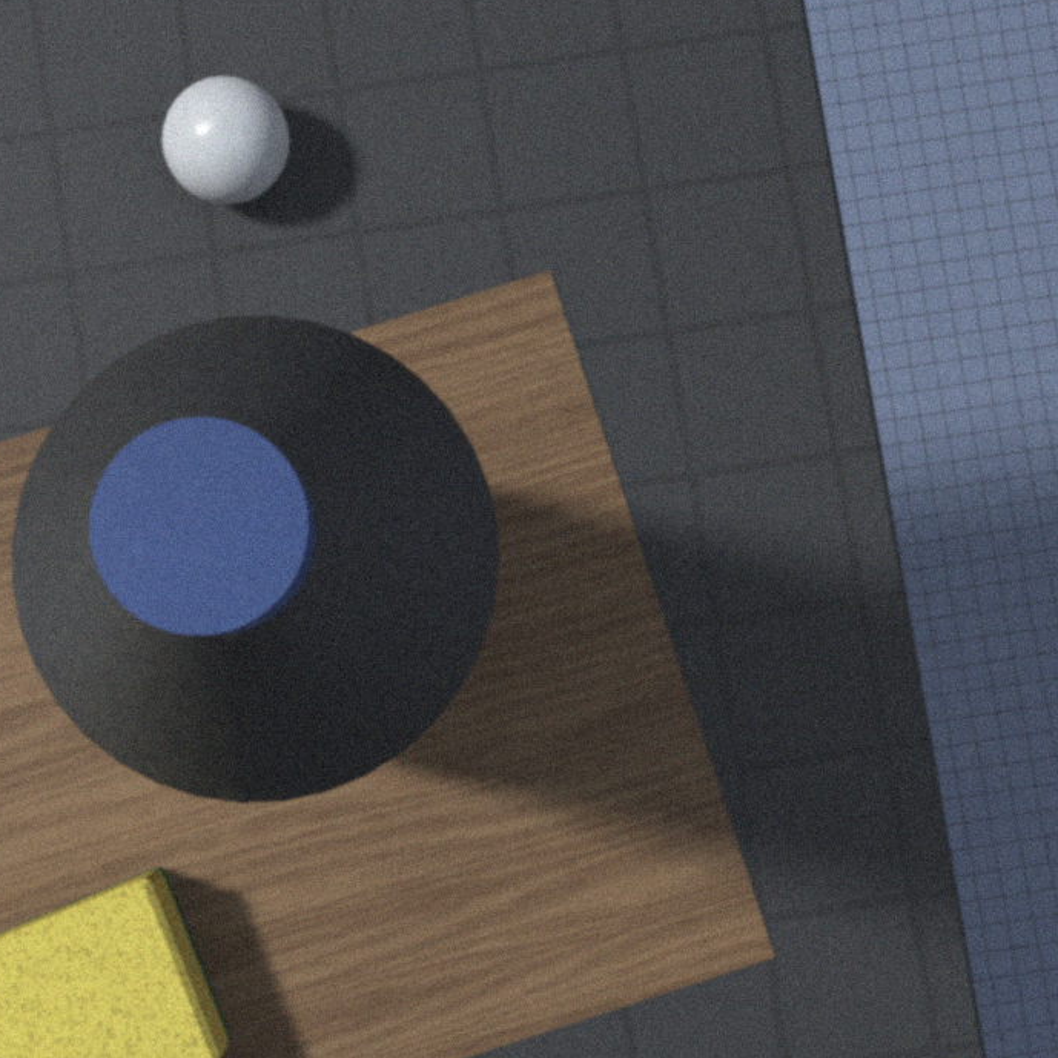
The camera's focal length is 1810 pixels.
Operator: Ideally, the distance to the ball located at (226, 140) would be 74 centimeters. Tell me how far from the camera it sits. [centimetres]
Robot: 53
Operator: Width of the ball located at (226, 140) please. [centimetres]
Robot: 4
